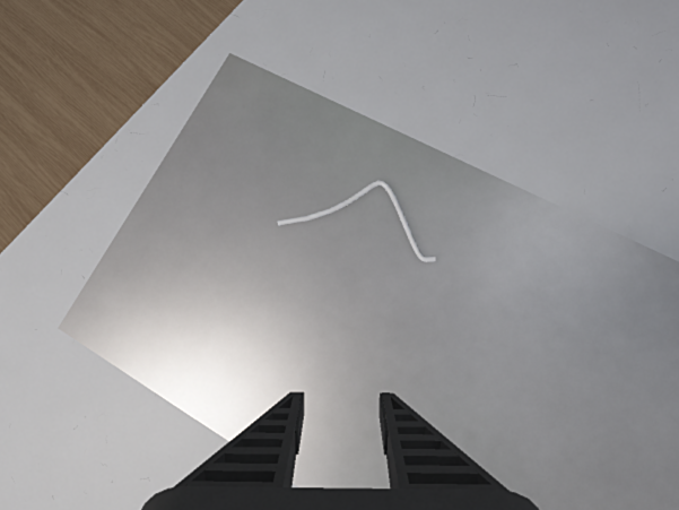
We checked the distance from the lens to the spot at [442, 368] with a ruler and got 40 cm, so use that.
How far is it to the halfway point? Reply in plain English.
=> It works out to 20 cm.
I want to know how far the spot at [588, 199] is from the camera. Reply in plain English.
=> Seen from the camera, the spot at [588, 199] lies at a depth of 41.4 cm.
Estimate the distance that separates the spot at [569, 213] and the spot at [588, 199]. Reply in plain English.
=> The spot at [569, 213] and the spot at [588, 199] are 2.3 cm apart.
